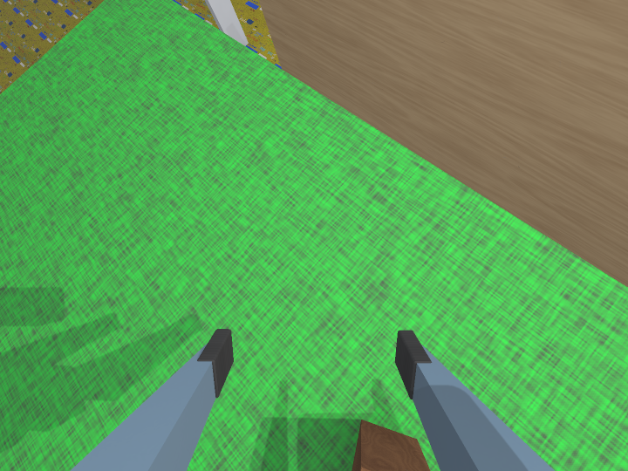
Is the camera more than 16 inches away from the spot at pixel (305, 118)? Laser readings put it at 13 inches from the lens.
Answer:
nope
